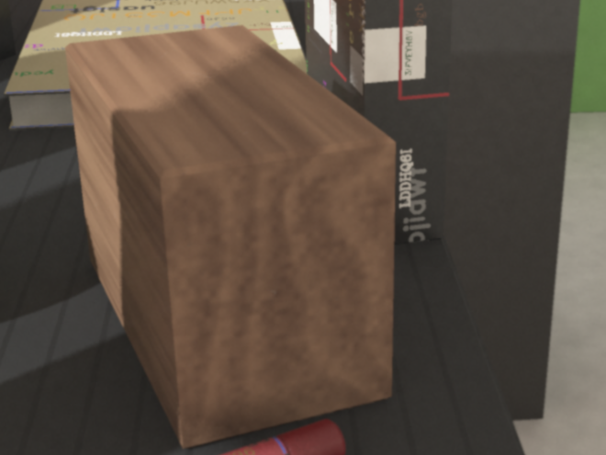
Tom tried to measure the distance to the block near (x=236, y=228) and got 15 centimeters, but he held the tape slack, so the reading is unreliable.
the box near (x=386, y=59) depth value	33 centimeters
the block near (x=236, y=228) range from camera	24 centimeters
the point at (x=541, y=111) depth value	161 centimeters
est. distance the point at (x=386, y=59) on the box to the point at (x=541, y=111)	132 centimeters
